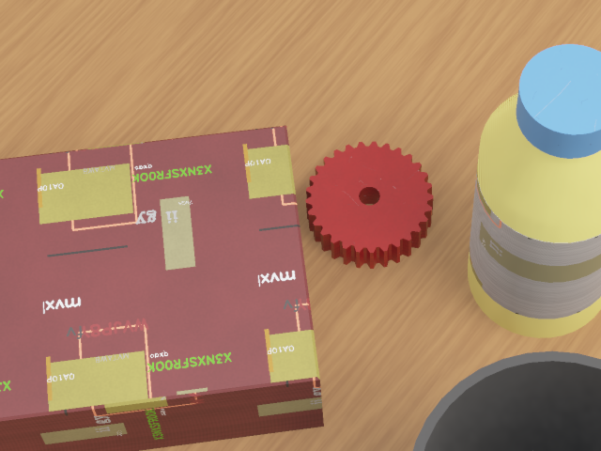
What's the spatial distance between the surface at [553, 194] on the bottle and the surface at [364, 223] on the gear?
about 10 centimetres

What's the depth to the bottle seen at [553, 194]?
about 48.4 centimetres

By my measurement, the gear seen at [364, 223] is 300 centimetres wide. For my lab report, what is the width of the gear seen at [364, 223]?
That 300 centimetres doesn't fit this picture. I'd estimate 4.3 centimetres.

